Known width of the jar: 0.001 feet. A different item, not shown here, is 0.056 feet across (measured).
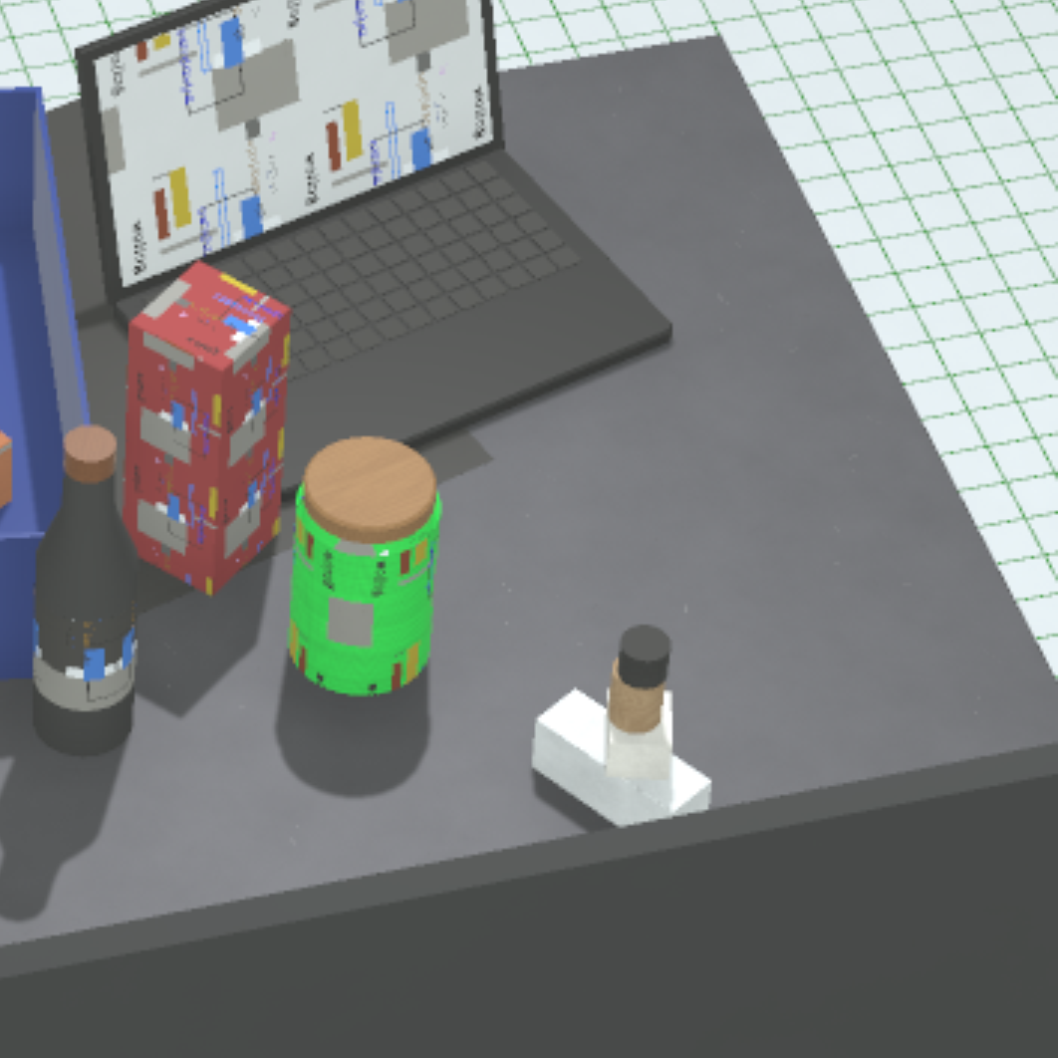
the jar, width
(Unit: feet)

It looks closer to 0.3 feet, so I'd double-check that 0.001 feet.

